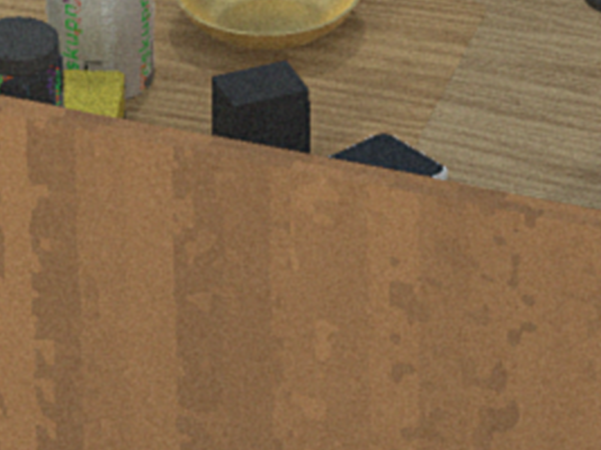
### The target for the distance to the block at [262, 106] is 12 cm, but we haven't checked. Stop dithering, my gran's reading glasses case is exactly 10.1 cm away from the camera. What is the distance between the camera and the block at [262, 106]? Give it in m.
4.65 metres.

